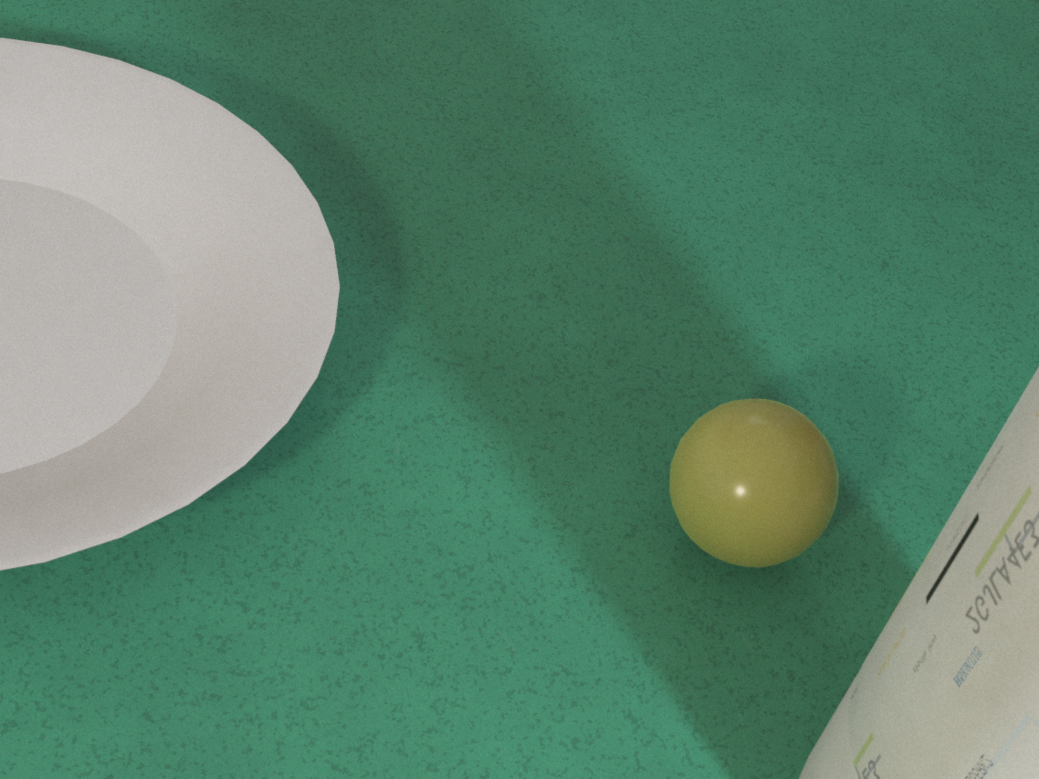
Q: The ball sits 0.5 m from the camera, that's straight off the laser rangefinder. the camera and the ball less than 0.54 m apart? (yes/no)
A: yes
